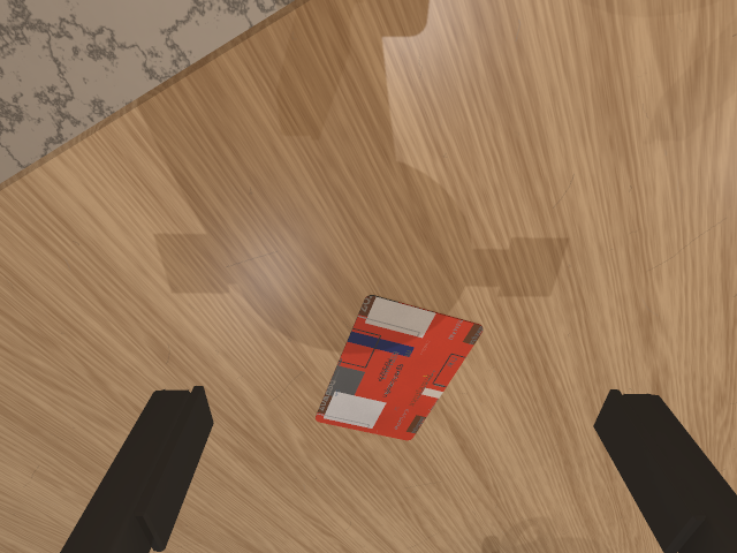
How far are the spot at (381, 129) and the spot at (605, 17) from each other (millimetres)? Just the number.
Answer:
69
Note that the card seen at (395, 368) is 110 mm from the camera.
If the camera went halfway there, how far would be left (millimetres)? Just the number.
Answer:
55
